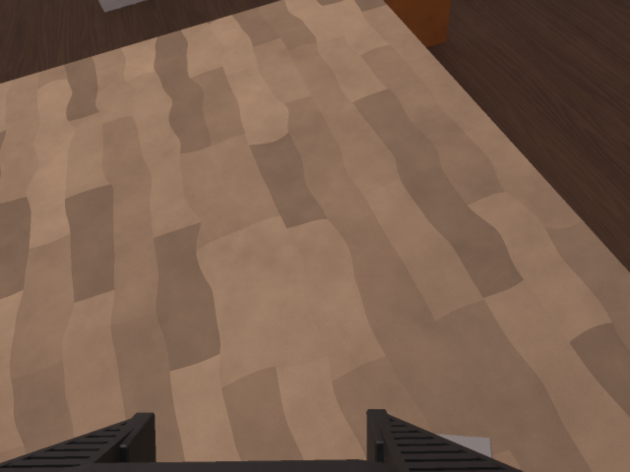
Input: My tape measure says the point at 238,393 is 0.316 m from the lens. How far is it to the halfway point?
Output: 0.158 m
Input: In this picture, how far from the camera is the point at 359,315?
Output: 0.339 m
